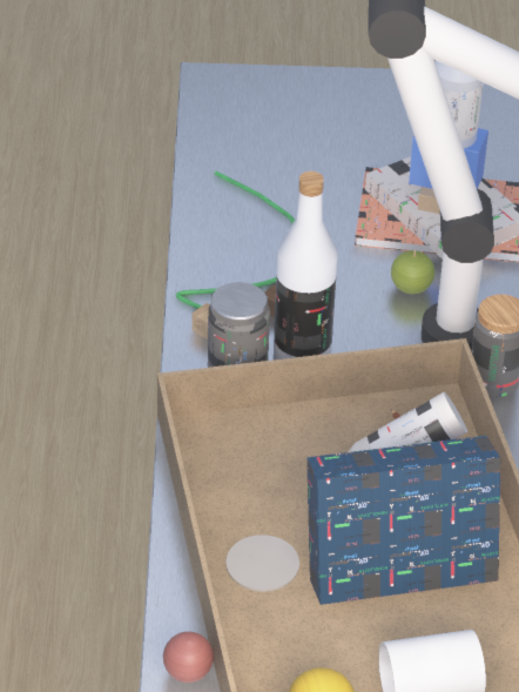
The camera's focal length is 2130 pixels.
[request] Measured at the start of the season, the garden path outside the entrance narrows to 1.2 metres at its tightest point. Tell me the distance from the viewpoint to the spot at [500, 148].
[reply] About 3.15 metres.
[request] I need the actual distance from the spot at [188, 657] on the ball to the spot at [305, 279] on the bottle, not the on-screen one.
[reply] About 0.54 metres.
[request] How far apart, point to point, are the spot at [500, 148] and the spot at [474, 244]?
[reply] About 0.51 metres.
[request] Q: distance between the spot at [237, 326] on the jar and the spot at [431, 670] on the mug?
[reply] About 0.57 metres.
